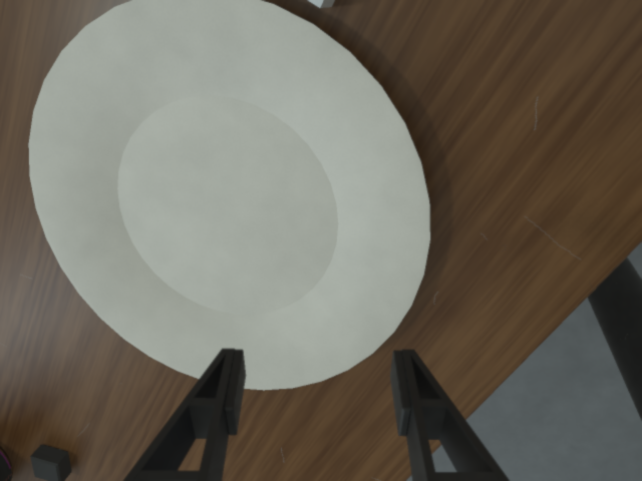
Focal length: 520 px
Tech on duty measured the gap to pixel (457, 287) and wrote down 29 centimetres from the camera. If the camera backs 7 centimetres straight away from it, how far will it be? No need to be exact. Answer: 36 centimetres
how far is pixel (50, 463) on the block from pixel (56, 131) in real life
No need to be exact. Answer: 29 centimetres
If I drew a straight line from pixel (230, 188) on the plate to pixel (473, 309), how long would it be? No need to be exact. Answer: 15 centimetres
